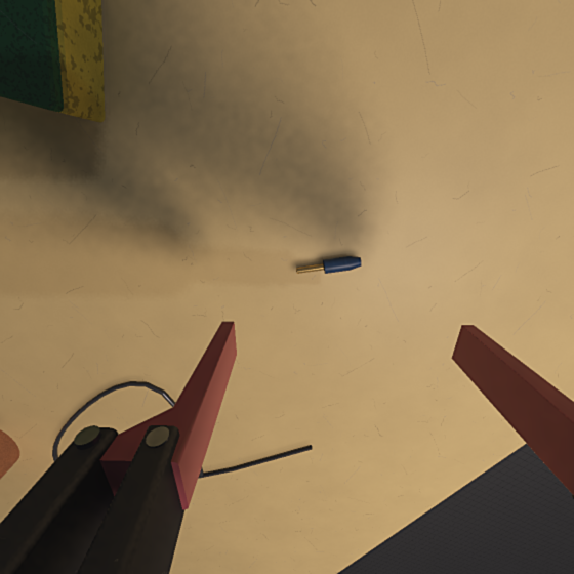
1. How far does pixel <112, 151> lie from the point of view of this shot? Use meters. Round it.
0.15 meters
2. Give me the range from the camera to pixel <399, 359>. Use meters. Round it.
0.2 meters
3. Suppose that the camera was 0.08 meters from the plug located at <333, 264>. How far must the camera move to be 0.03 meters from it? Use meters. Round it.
0.05 meters
